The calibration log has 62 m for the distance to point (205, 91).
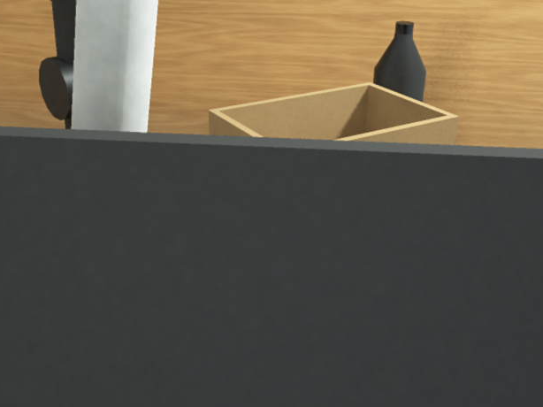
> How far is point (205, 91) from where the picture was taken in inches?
62 m can't be right. It looks like about 62 inches.
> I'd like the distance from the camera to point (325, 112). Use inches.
43.5 inches
